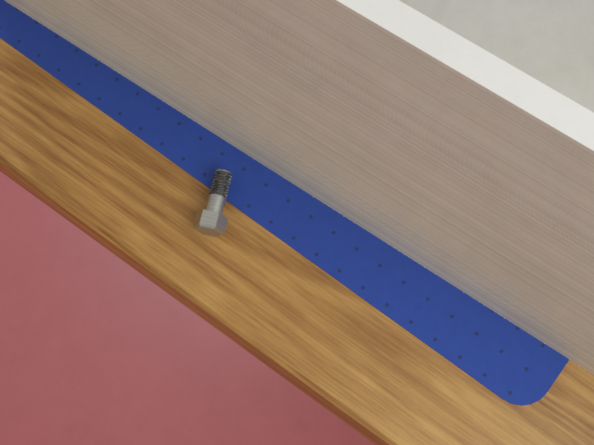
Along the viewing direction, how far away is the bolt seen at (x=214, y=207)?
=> 437mm
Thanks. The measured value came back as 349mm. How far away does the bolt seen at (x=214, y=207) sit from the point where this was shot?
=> 349mm
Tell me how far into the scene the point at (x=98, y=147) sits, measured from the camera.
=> 366mm
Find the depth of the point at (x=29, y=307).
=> 927mm
